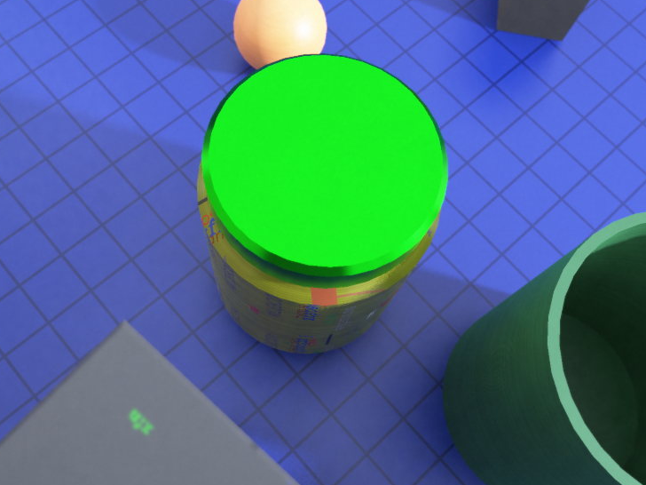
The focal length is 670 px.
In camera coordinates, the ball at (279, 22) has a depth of 266 millimeters.
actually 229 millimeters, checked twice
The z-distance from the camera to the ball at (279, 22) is 229 millimeters.
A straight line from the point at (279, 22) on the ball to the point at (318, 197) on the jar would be 105 millimeters long.
